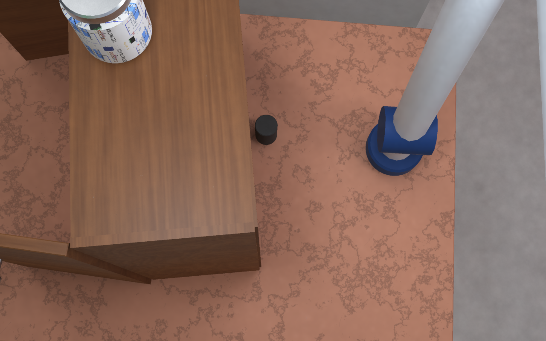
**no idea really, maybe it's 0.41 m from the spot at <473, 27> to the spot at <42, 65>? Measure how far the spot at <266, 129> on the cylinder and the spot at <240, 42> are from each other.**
0.424 m

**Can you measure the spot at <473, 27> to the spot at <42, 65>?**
0.832 m

